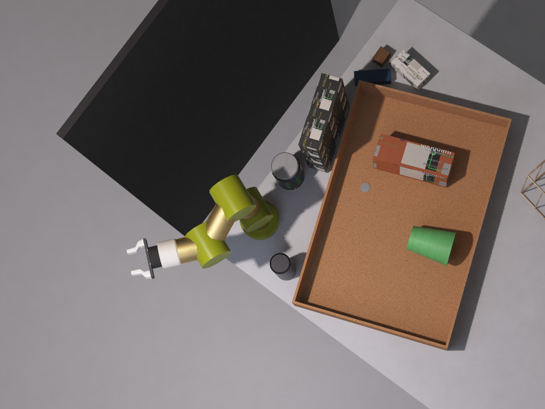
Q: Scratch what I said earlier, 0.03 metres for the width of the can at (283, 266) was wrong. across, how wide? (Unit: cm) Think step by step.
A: Distance ≈ 286.8 cm
Endpoints: (275, 274), (290, 259)
Span in pixels = √((290 - 275)² + (274 - 259)²) = 21 px
Focal length ≈ 1160 px
Real span = distance · span in pixels / focal length = 286.8 · 21 / 1160 = 5.2 cm
